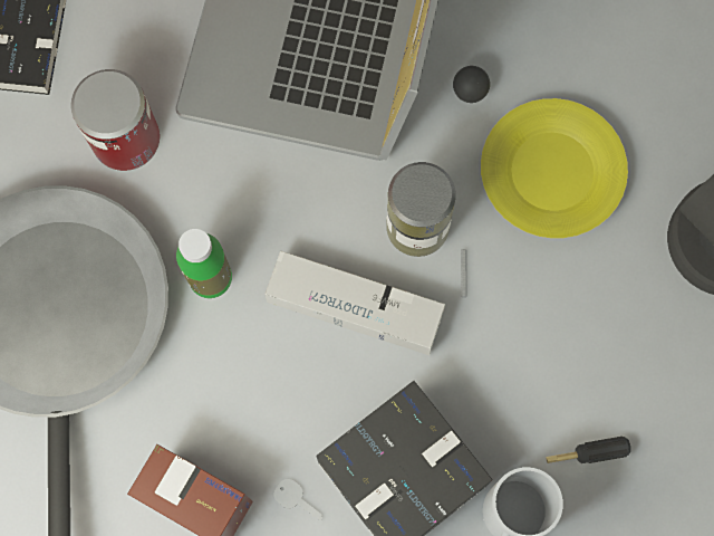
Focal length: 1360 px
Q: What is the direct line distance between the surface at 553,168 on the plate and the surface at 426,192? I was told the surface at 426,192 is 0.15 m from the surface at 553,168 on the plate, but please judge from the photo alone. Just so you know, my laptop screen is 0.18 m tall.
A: About 0.19 m.
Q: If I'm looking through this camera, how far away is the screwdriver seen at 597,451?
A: About 1.35 m.
